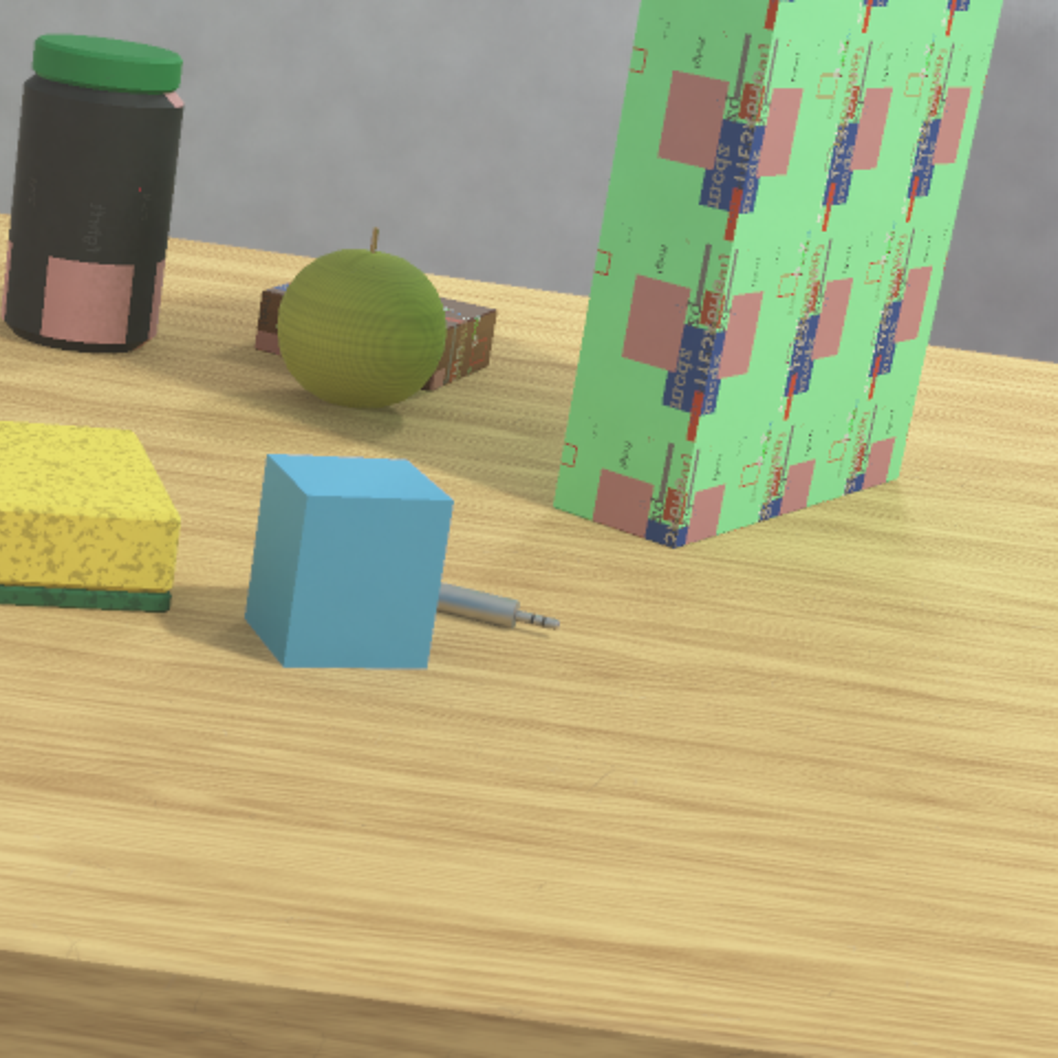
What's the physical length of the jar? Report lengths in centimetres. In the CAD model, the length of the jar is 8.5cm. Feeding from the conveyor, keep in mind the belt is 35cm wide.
8.5cm

